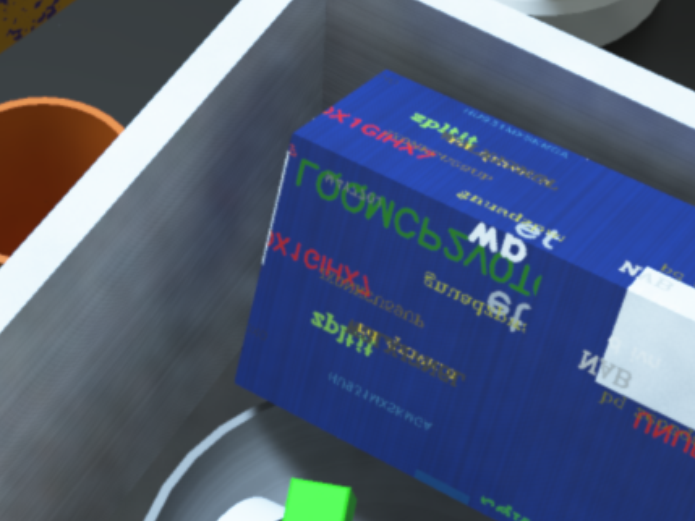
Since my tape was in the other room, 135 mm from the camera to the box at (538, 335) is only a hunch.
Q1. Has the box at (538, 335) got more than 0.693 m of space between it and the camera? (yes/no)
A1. no

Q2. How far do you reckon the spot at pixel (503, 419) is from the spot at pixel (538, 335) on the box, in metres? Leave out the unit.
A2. 0.033

